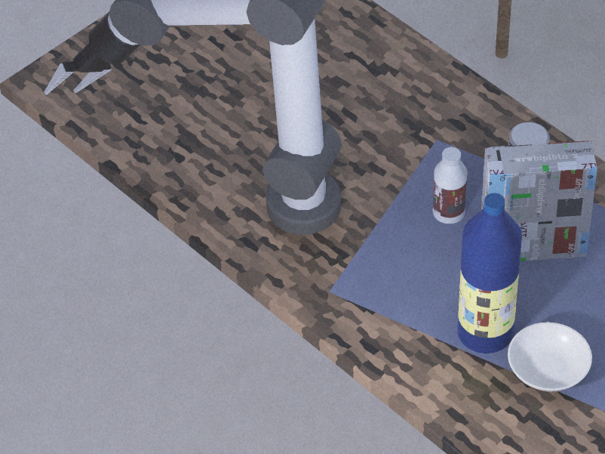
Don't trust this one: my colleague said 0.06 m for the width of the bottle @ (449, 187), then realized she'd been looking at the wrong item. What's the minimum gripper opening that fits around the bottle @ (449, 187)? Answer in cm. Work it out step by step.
Distance ≈ 353.4 cm
Opposite edges: (434, 184), (466, 186)
Apparent size = sqrt((466 - 434)^2 + (186 - 184)^2) = 32 px
Focal length ≈ 2210 px
True size = distance * apparent size / focal length = 353.4 * 32 / 2210 = 5.1 cm
